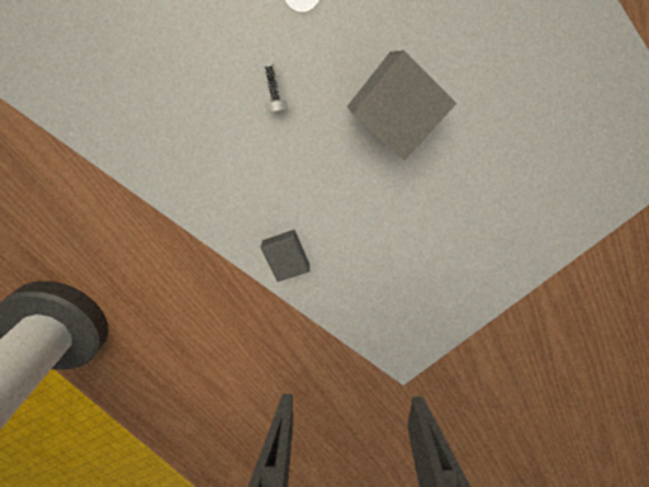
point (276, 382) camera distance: 39.5 centimeters.
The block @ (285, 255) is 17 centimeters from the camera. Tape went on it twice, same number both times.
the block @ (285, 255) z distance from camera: 17 centimeters.
